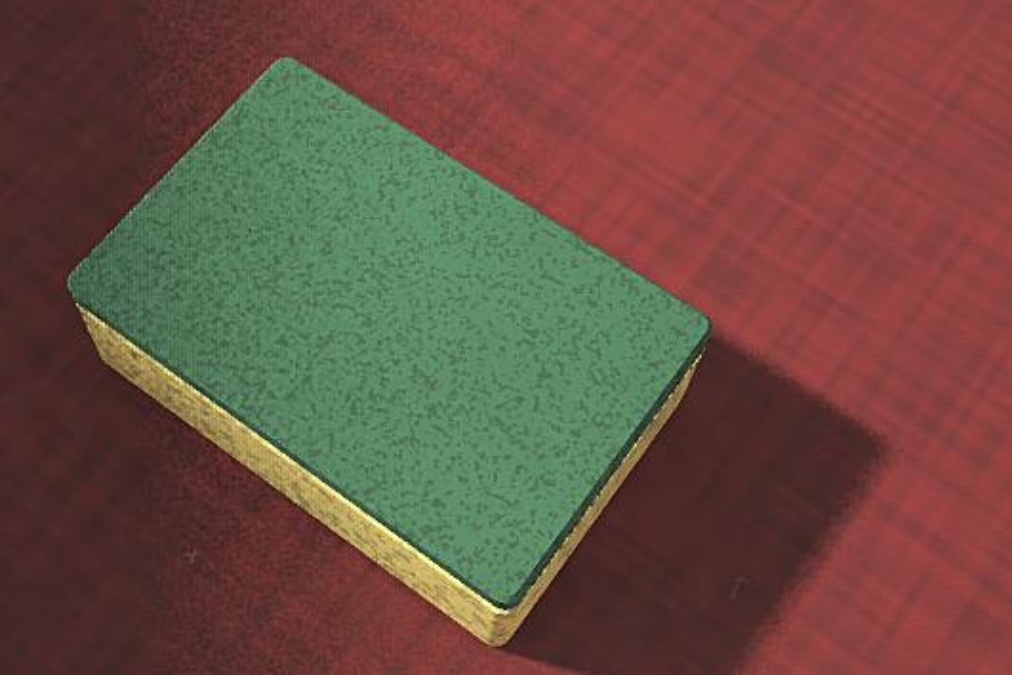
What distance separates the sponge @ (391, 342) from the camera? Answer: 9.3 in.
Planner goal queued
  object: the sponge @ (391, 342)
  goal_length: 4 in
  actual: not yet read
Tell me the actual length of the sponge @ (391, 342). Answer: 3.9 in.
